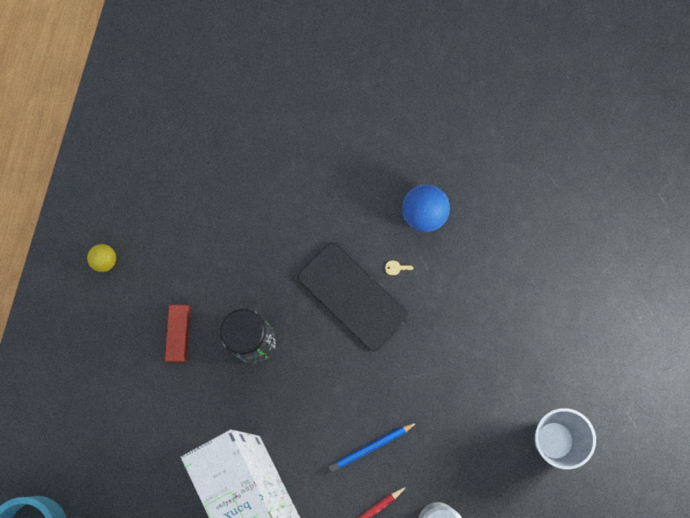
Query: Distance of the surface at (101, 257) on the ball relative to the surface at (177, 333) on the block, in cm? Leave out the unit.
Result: 15.3
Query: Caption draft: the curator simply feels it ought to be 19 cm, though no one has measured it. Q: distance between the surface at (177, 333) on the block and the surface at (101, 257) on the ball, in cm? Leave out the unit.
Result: 15.3
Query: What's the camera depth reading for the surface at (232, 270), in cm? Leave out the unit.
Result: 127.1
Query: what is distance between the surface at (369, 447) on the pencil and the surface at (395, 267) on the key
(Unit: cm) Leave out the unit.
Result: 25.3
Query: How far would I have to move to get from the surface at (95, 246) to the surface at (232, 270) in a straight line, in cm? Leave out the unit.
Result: 19.8
